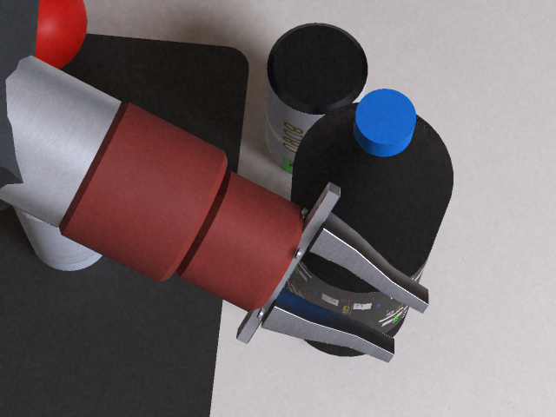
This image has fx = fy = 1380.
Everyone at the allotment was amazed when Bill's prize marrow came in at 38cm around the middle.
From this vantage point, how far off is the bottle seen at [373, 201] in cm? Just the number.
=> 71
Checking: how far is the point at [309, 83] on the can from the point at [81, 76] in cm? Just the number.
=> 21
